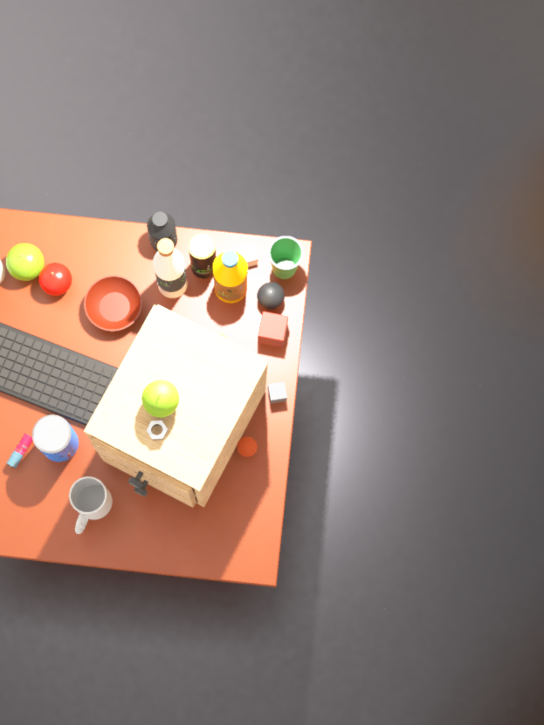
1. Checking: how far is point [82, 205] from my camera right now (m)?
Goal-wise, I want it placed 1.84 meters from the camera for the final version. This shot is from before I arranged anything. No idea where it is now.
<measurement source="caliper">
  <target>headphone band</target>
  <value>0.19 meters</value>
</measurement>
3.3 m
